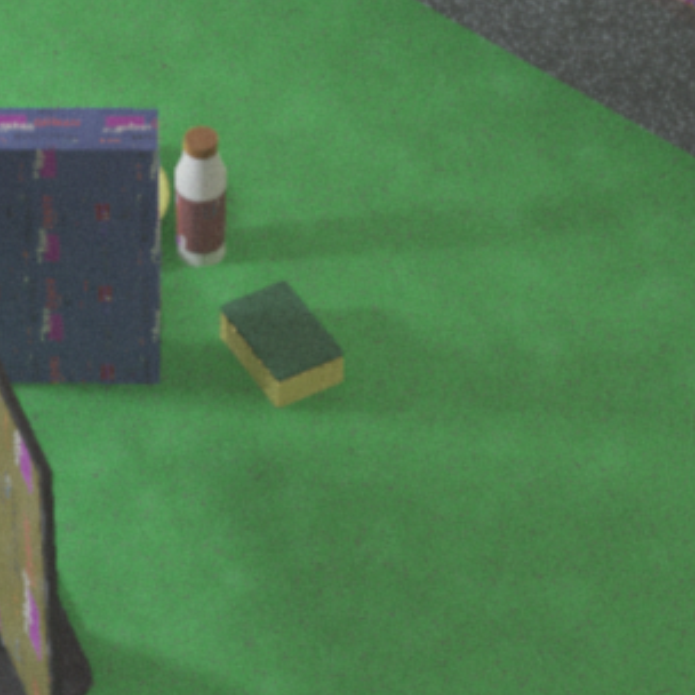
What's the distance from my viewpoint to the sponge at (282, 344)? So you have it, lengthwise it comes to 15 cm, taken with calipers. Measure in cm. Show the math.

Real span = 15.0 cm (as stated)
Edges: (243, 294), (318, 389)
Span in pixels = sqrt((318 - 243)**2 + (389 - 294)**2) = 121 px
Focal length ~ 3660 px
Distance from the camera = focal length * real span / span in pixels = 3660 * 15.0 / 121 = 453.7 cm
